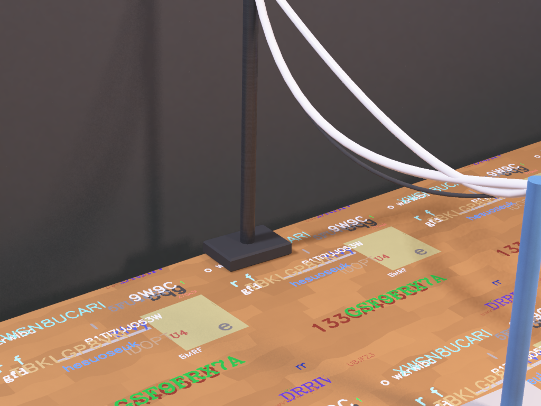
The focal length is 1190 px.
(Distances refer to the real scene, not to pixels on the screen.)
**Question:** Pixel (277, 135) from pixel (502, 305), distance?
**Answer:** ~37.4 centimetres

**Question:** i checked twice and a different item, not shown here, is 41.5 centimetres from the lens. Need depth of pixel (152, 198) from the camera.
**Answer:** ~129.8 centimetres

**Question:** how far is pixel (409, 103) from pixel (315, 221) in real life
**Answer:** ~29.4 centimetres

